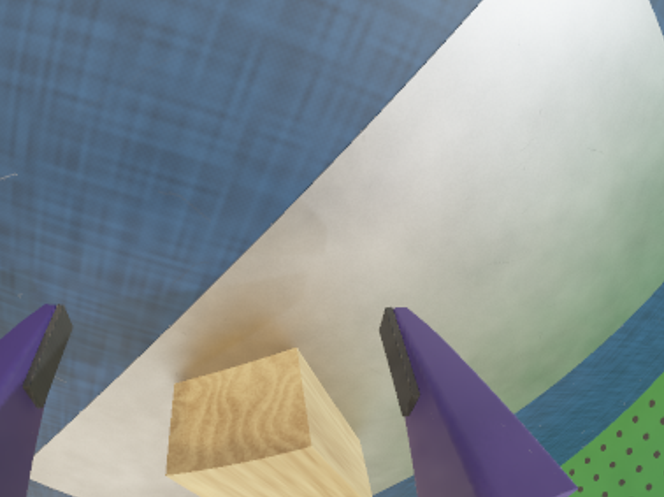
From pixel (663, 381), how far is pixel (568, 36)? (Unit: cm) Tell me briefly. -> The vector from pixel (663, 381) to pixel (568, 36) has a length of 52.6 centimeters.
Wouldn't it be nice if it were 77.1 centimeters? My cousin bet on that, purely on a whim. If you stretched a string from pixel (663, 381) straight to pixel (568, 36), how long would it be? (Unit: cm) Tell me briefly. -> Pixel (663, 381) and pixel (568, 36) are 52.6 centimeters apart.
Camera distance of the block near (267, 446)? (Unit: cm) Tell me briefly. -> The depth of the block near (267, 446) is 13.7 centimeters.
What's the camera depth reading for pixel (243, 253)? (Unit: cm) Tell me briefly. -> Pixel (243, 253) sits 13.6 centimeters from the camera.
